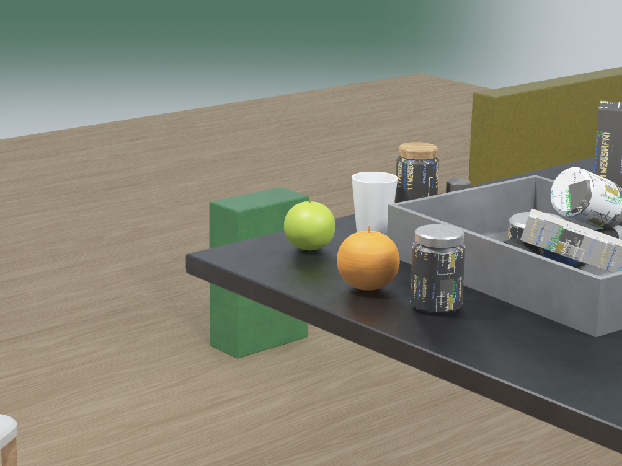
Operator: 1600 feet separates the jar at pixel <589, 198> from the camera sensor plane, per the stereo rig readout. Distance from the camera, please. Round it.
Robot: 1600 feet can't be right. It looks like about 6 feet.
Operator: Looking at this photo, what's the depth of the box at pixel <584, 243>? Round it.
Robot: I'd say 6 feet.
